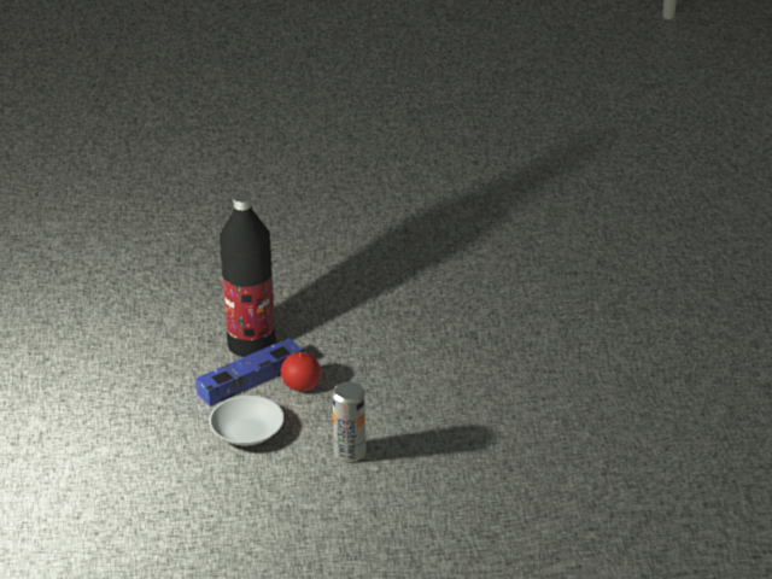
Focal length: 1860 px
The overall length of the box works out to 0.2 metres.
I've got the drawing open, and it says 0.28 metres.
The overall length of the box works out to 0.28 metres.
